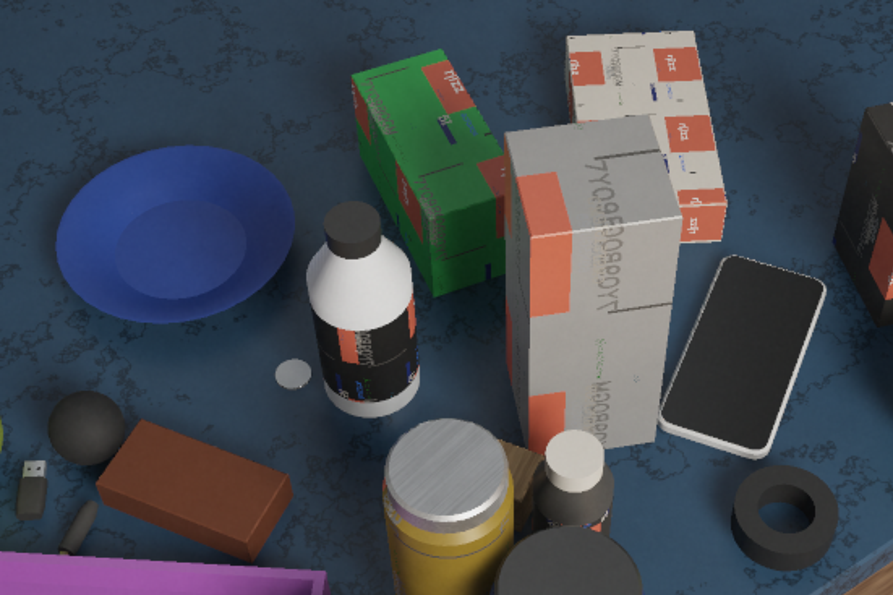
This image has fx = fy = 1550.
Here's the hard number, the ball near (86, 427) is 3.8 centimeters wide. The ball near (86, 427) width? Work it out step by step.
Physical span = 3.8 cm, as given
So the width is 3.8 cm.
